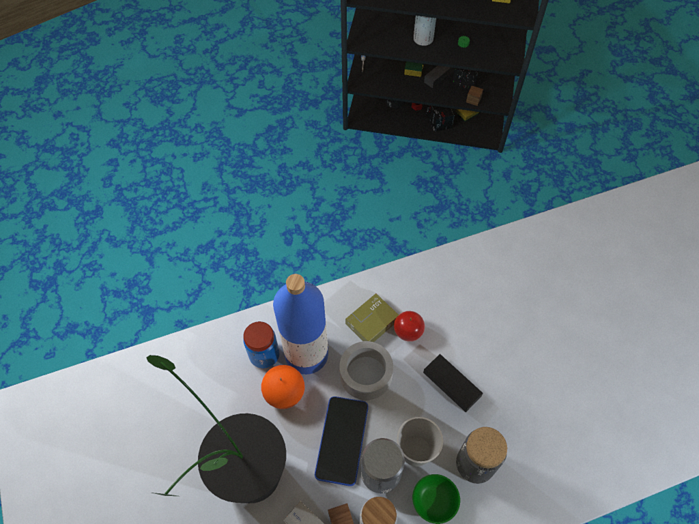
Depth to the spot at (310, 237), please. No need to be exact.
2.33m
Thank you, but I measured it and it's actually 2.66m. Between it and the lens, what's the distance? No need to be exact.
2.66m
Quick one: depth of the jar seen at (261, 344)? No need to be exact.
1.45m
